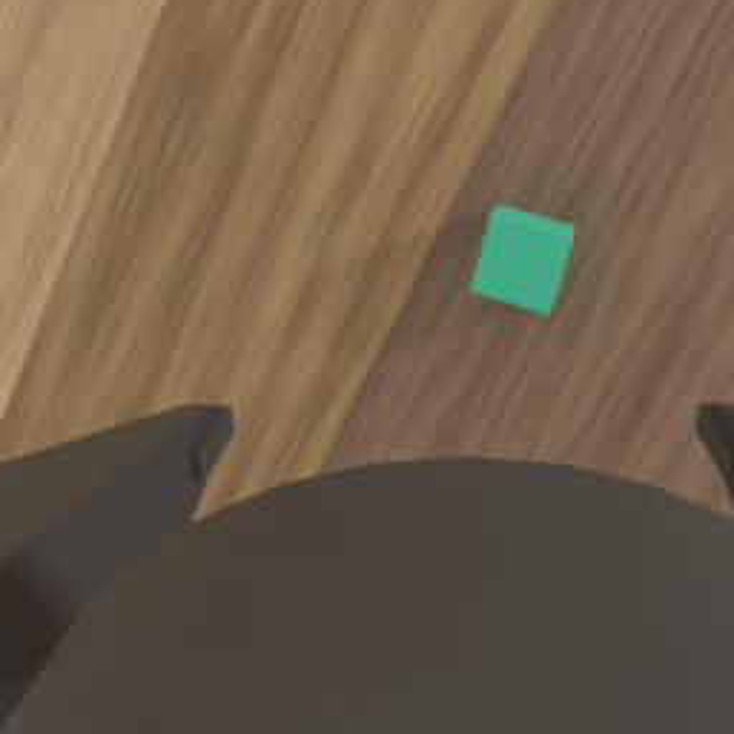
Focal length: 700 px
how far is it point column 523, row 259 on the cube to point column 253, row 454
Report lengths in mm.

About 147 mm apart.

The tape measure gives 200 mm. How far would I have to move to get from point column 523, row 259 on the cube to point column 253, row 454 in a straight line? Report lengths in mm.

200 mm, as you mentioned.

